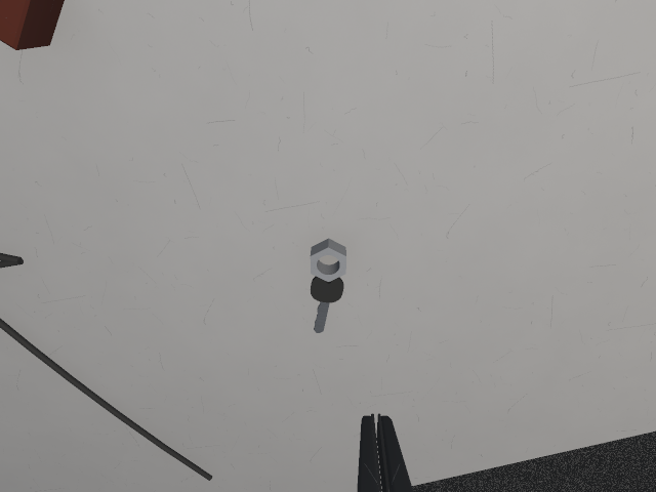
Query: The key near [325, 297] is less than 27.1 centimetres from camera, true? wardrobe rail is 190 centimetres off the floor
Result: No.
